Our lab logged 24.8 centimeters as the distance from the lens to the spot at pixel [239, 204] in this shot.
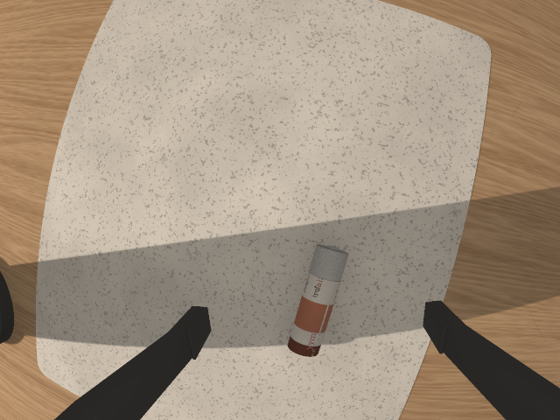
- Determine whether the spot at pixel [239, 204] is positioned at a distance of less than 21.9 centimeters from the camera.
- no
